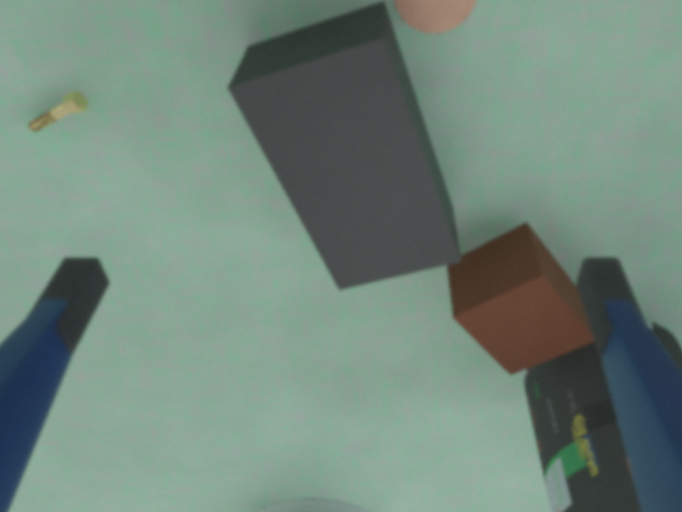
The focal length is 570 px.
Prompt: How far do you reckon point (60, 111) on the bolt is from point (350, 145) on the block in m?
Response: 0.099 m.

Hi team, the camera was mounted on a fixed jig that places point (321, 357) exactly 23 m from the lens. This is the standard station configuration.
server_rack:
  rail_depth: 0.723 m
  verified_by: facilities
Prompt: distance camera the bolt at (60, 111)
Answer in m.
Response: 0.192 m.

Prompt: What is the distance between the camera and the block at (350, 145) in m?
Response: 0.166 m.

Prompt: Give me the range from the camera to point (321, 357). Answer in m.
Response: Roughly 0.282 m. The 23 m figure must have the wrong number or unit.

